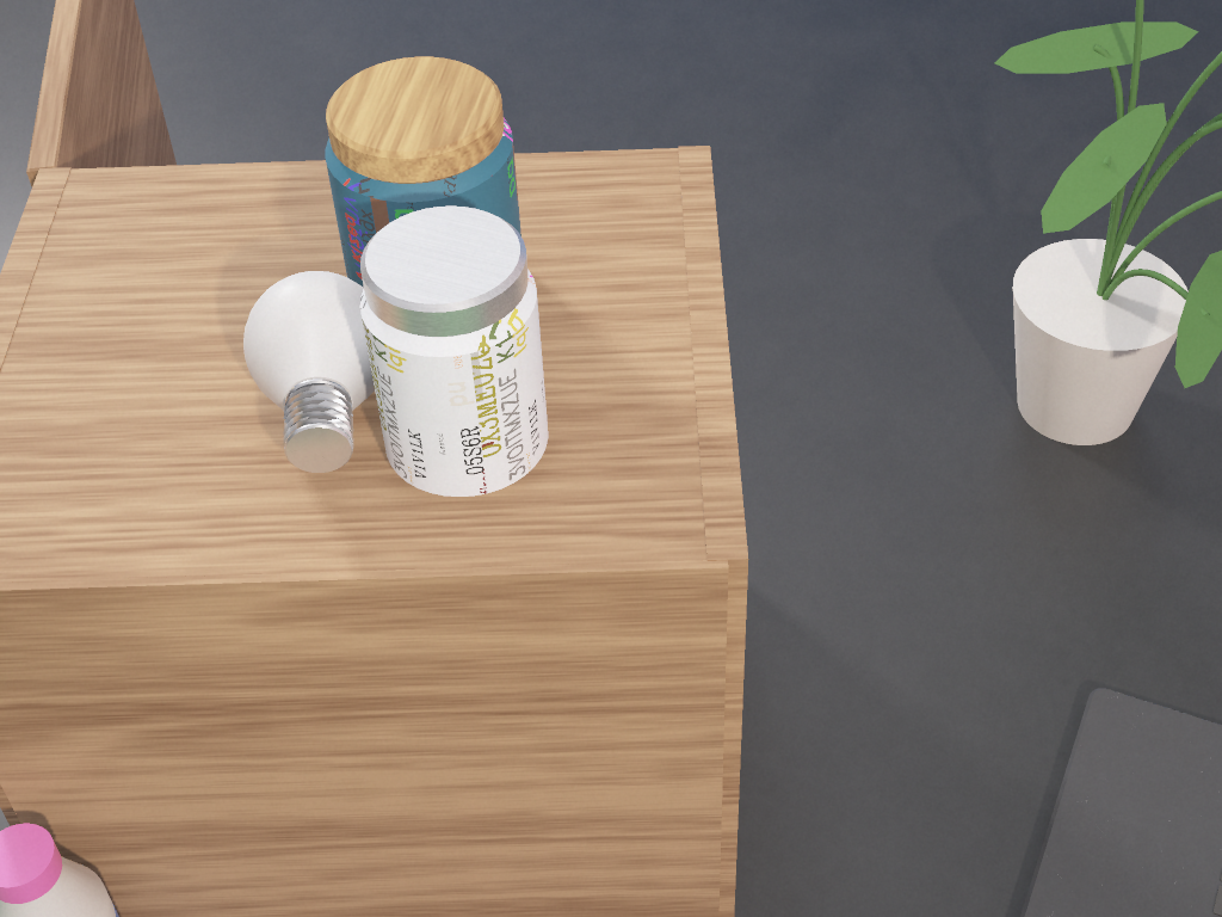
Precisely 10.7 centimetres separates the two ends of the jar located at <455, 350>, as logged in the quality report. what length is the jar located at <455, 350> 10.7 centimetres
